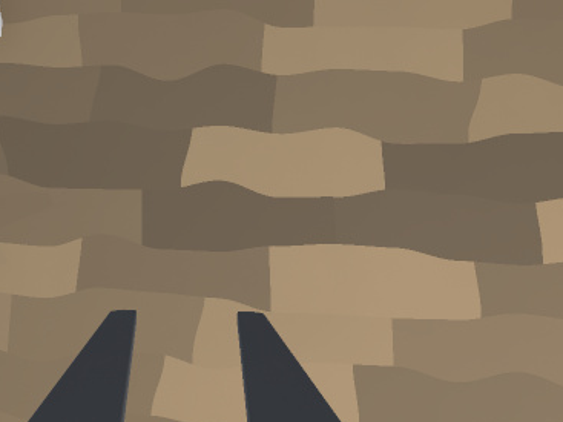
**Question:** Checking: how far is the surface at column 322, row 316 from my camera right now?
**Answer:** 249mm

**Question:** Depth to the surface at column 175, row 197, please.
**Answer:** 246mm

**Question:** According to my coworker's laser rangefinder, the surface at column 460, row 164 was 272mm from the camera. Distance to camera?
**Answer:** 272mm

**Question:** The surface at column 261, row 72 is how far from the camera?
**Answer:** 266mm

